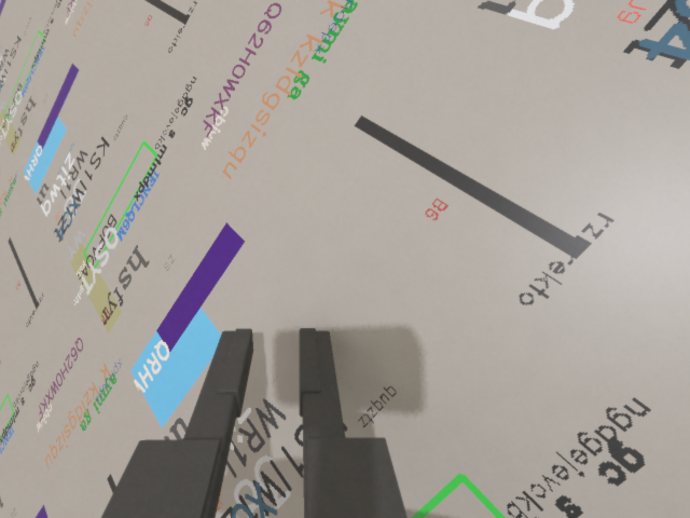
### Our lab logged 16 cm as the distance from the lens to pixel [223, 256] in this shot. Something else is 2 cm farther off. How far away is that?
It works out to 18 cm.

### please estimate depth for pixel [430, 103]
Depth: 13 cm.

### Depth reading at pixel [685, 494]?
Depth: 9 cm.

